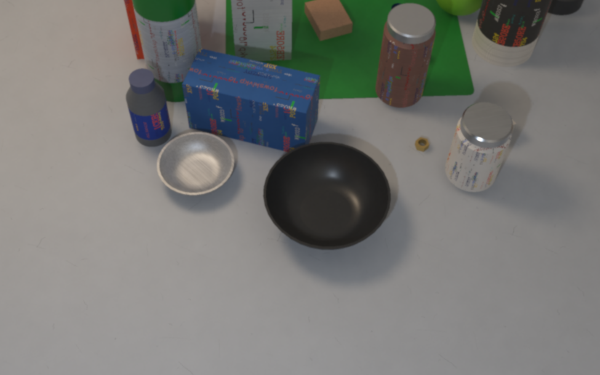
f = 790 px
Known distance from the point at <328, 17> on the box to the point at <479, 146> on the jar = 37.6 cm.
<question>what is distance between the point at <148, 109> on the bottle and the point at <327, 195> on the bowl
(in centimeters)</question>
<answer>27.5 cm</answer>
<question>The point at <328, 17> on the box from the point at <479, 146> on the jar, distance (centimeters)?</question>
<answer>37.6 cm</answer>
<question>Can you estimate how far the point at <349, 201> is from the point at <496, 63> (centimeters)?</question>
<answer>35.8 cm</answer>
